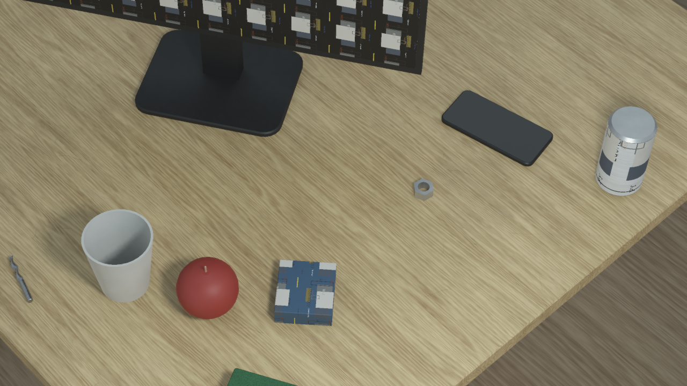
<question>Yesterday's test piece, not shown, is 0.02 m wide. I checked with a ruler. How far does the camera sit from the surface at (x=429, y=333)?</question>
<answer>About 1.89 m from the camera.</answer>
